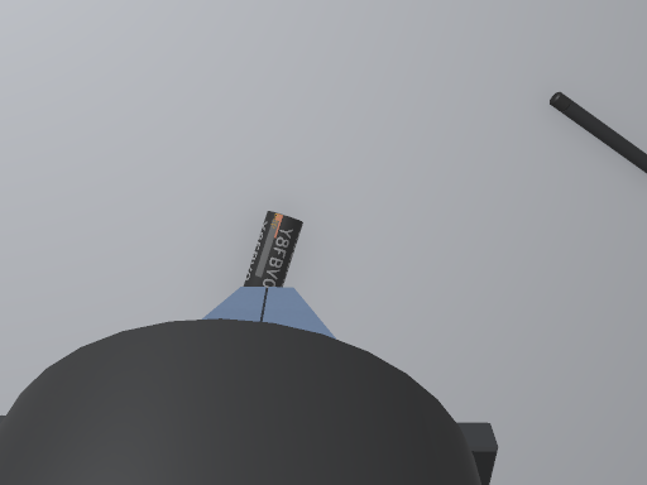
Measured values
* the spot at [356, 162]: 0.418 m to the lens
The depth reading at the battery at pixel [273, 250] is 0.382 m.
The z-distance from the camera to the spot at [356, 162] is 0.418 m.
